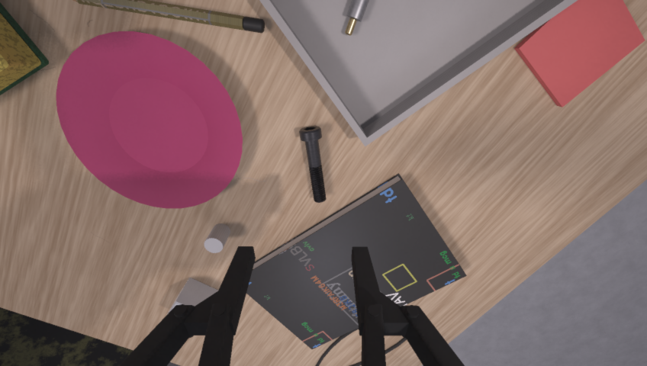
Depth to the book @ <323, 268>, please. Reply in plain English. Estimated at 29.5 cm.
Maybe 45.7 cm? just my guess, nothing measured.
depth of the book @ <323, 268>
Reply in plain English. 29.5 cm from the camera.
